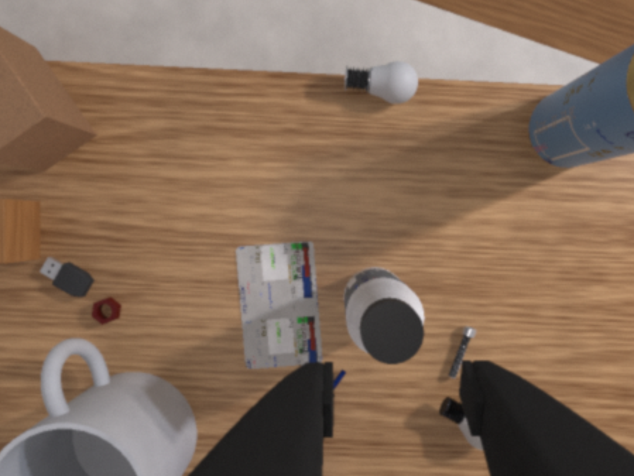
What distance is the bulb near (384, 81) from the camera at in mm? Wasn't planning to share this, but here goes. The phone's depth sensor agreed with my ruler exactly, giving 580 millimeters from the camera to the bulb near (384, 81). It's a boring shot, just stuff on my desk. 580 mm
